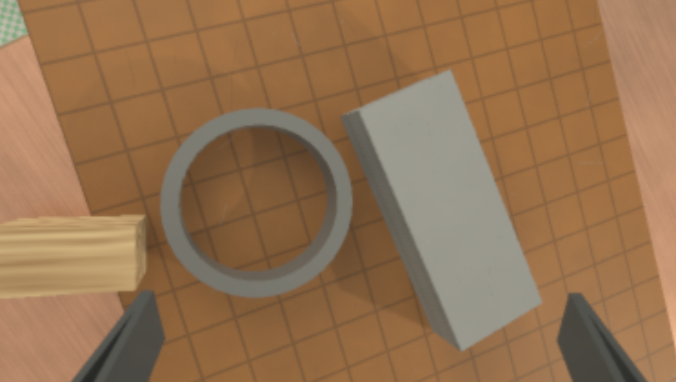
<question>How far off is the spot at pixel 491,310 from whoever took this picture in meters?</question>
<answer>Approximately 0.277 meters.</answer>
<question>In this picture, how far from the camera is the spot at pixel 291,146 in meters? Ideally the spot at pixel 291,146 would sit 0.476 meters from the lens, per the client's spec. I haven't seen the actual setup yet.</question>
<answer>It's 0.286 meters away.</answer>
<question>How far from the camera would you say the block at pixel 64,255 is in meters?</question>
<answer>About 0.223 meters from the camera.</answer>
